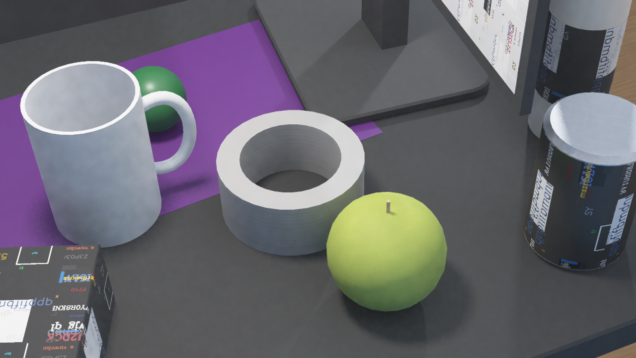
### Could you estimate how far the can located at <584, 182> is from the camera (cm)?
60.8 centimetres

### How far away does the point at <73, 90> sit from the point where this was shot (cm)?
68.9 centimetres

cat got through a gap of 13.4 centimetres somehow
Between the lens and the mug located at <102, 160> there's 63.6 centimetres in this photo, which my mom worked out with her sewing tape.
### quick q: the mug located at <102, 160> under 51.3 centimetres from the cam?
no

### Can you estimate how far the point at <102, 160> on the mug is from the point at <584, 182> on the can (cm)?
32.2 centimetres

